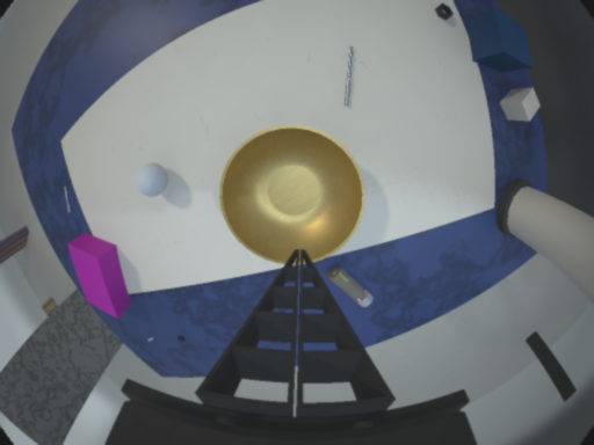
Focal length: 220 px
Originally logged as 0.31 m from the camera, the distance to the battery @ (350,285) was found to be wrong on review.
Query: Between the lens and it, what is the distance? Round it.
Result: 0.26 m.
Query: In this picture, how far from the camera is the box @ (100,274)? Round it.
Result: 0.25 m.
